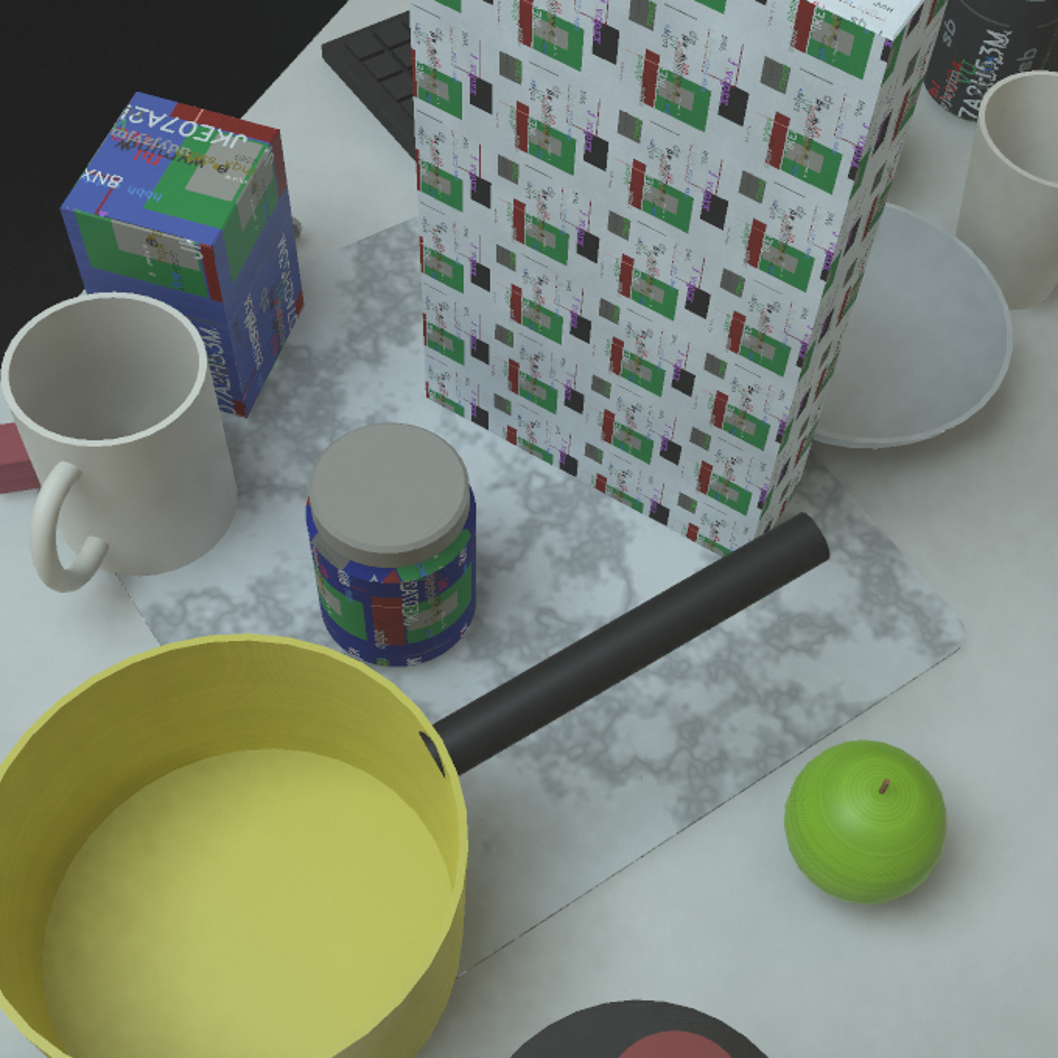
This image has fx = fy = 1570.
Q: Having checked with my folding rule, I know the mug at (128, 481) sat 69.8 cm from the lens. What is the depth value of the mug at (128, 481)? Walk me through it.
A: Distance ≈ 69.8 cm (your figure)
No estimate is needed, so the answer is 69.8 cm.
